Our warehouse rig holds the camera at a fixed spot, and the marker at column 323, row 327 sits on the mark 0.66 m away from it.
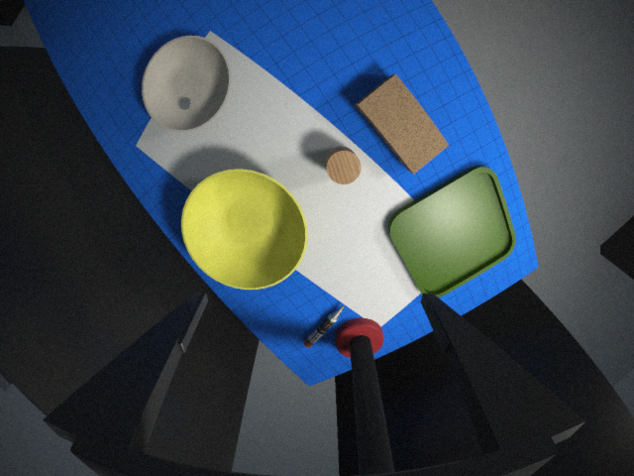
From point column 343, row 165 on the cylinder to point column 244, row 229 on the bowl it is 0.236 m.
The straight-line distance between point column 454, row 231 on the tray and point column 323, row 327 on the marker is 0.354 m.
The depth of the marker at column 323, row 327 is 0.66 m.
